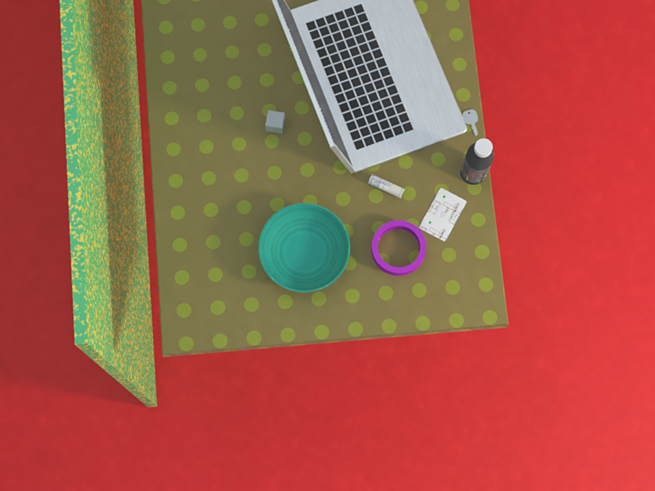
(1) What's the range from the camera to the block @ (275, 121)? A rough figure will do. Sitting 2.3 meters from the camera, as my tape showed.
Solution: 2.3 meters
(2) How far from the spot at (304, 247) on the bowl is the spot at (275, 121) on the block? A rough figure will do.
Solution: 0.2 meters
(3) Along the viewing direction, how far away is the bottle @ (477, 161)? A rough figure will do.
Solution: 2.2 meters
